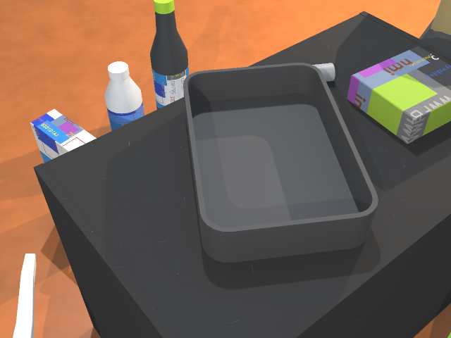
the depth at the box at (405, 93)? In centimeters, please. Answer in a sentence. The box at (405, 93) sits about 48.5 cm away.
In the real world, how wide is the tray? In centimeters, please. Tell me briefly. About 13.1 cm.
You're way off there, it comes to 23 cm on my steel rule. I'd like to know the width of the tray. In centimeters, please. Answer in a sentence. I'll go with the given 23 cm.
